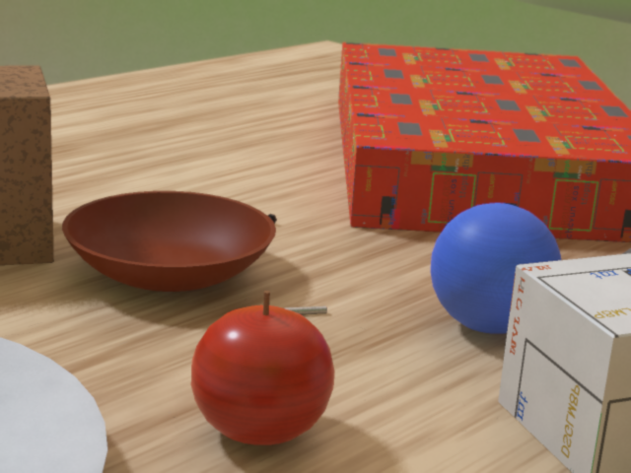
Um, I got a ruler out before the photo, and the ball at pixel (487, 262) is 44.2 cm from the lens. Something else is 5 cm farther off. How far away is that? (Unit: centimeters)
49.2 cm.
